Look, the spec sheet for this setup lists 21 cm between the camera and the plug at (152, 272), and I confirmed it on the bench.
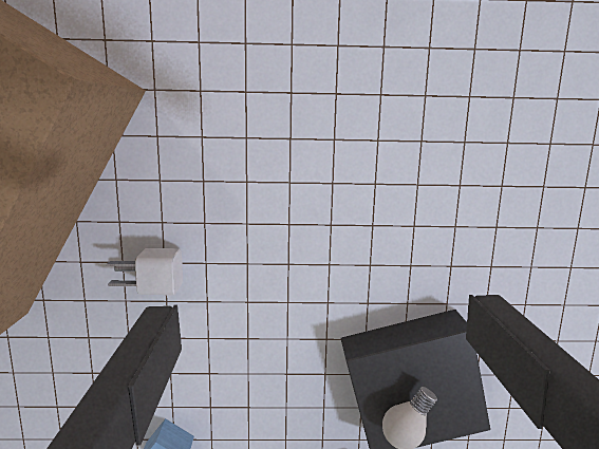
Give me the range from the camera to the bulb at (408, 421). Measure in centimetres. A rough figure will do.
The range from the camera to the bulb at (408, 421) is 21 cm.

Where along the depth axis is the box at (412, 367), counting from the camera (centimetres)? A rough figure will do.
The camera depth at the box at (412, 367) is 22 cm.

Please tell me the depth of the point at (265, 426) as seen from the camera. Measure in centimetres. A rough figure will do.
The depth of the point at (265, 426) is 25 cm.

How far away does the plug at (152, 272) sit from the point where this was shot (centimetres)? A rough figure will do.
Relative to the camera, the plug at (152, 272) sits at a depth of 21 cm.

